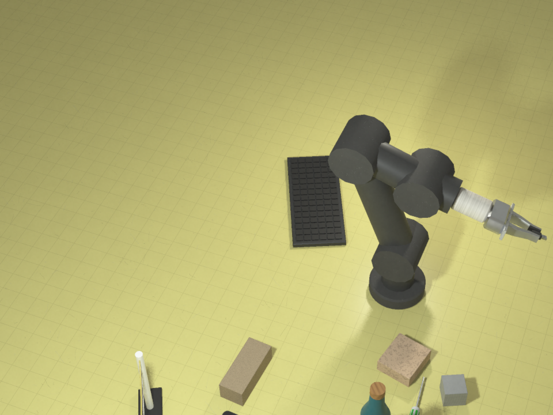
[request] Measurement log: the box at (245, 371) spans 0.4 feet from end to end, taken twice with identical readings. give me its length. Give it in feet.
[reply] The longest visible dimension of the box at (245, 371) is 0.4 feet.
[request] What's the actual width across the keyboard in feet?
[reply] The keyboard has a width of 0.4 feet.
